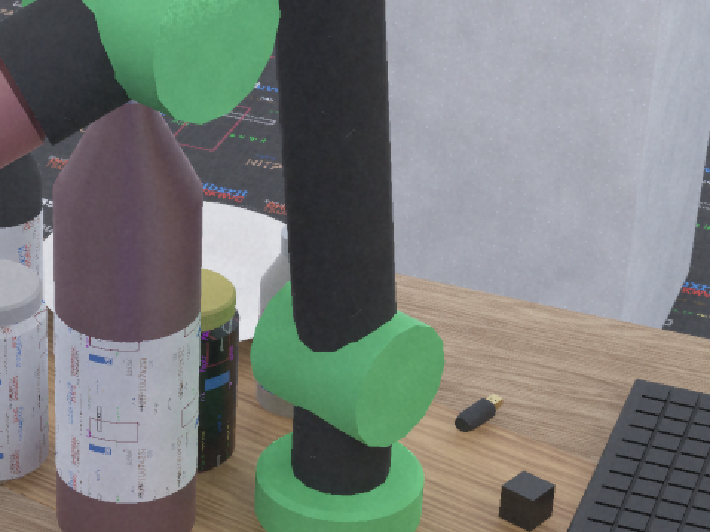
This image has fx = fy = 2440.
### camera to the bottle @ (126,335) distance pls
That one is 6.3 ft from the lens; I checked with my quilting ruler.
The distance from the camera to the bottle @ (126,335) is 6.3 ft.

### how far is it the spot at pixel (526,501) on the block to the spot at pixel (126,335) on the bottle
Taking depth into account, the spot at pixel (526,501) on the block and the spot at pixel (126,335) on the bottle are 1.3 ft apart.

